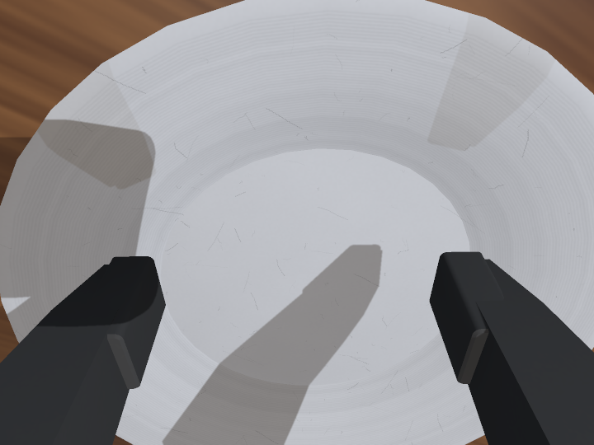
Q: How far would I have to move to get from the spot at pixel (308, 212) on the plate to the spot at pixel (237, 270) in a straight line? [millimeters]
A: 29mm
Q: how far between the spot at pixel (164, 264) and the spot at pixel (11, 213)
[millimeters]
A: 41mm
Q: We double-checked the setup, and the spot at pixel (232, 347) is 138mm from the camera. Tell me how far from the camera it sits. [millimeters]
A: 138mm
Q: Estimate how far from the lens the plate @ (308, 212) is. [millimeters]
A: 111mm
